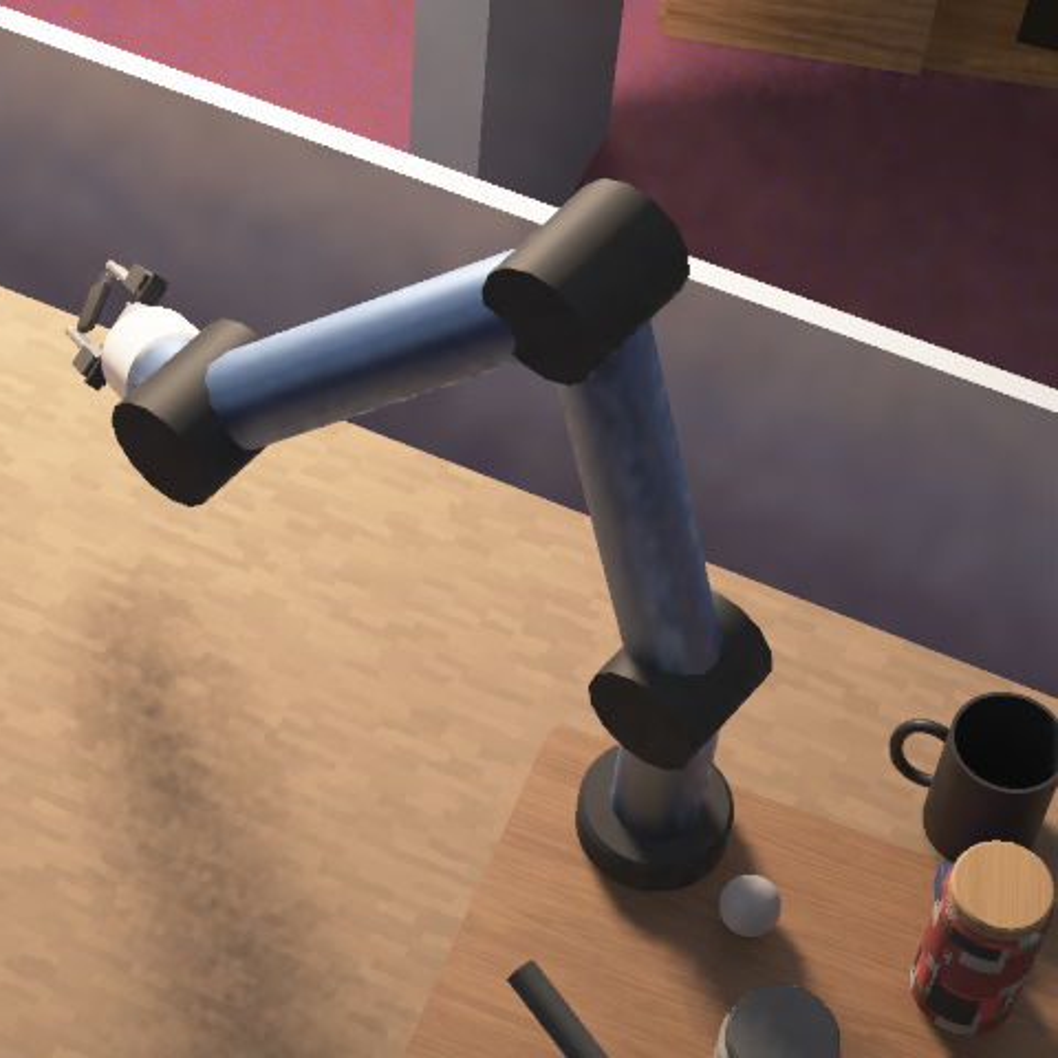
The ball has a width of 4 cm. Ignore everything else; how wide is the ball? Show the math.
Real size = 4.0 cm (from the question)
So the width is 4.0 cm.
